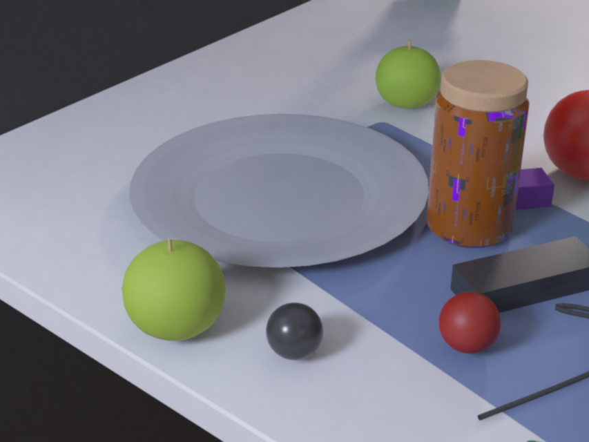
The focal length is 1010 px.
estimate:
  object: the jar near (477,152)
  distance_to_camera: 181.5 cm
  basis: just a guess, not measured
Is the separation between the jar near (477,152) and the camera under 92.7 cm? Yes.
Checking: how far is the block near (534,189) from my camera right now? 85.3 cm from the camera.
